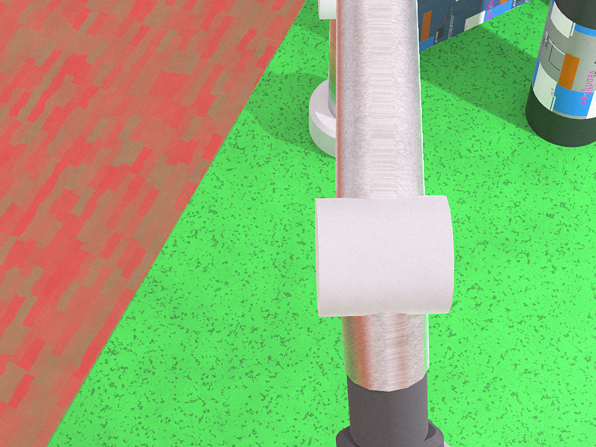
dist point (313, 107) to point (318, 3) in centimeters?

13.4

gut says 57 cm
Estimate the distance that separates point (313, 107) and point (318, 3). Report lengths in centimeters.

13.4

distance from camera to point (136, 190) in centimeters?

214.2

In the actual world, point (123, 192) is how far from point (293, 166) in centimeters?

111.1

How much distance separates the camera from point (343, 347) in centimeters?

63.3

